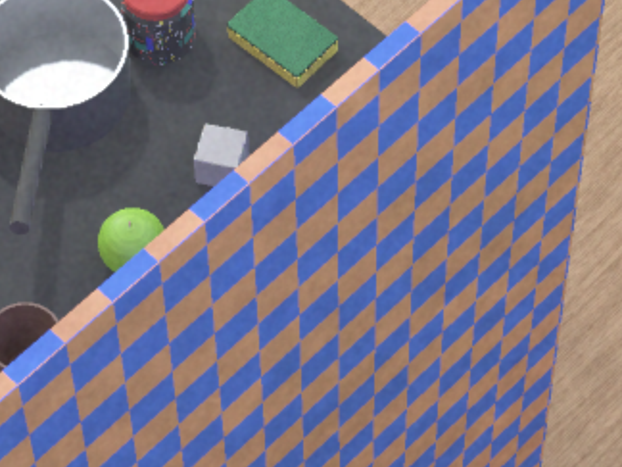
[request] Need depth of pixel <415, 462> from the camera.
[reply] around 3.3 m
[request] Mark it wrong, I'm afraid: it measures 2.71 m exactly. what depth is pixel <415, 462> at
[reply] 2.71 m
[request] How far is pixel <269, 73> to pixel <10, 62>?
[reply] around 0.25 m
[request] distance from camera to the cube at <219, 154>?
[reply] around 2.51 m
